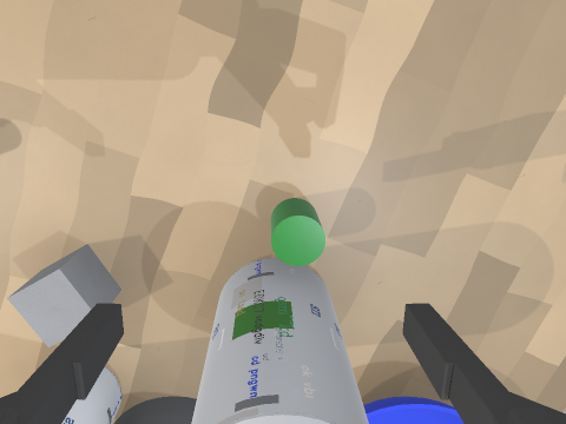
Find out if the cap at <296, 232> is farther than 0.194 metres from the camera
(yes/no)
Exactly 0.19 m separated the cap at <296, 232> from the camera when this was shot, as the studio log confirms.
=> no
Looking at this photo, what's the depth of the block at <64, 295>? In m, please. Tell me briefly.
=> 0.193 metres from the camera.
